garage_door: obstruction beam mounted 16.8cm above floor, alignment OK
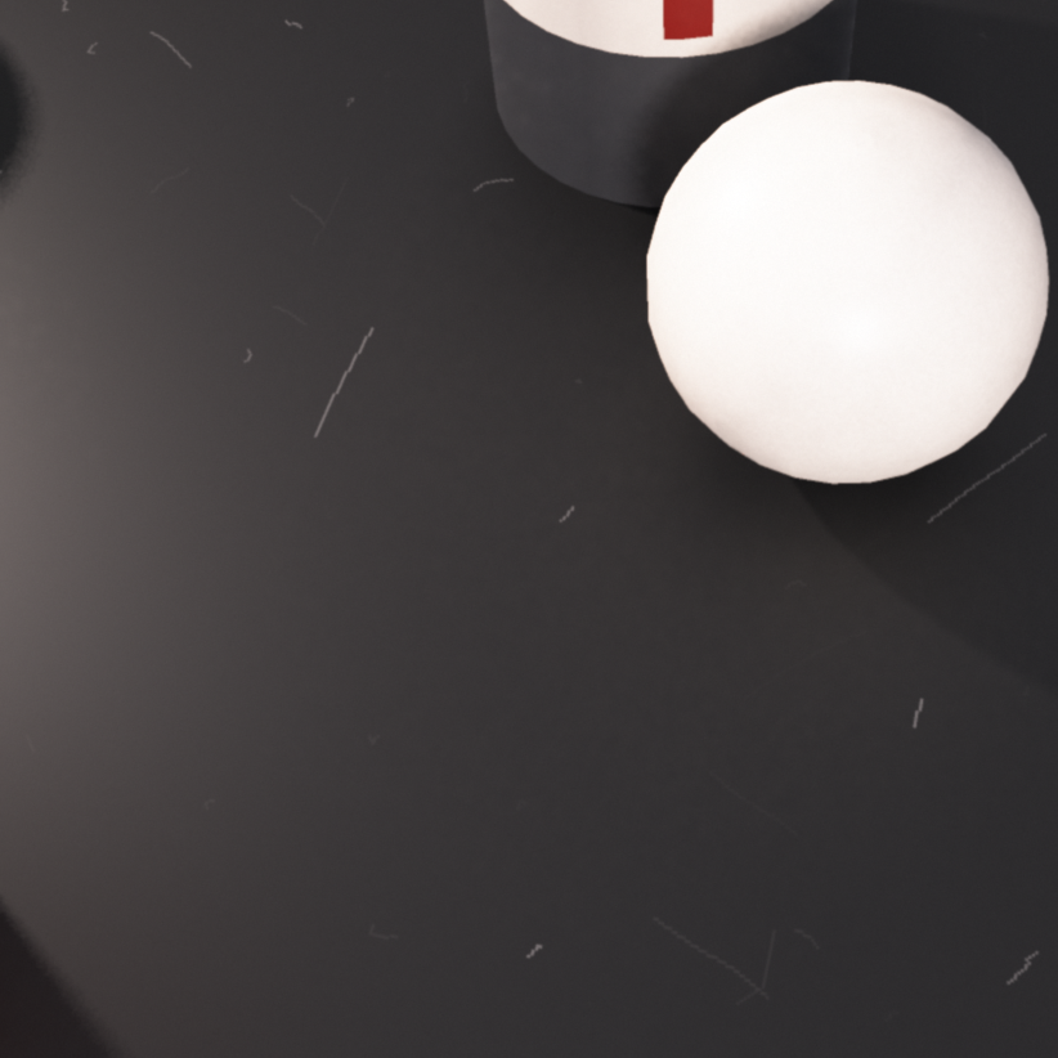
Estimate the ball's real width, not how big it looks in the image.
Just about 6.4cm.
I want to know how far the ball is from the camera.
It's 24.5cm away.
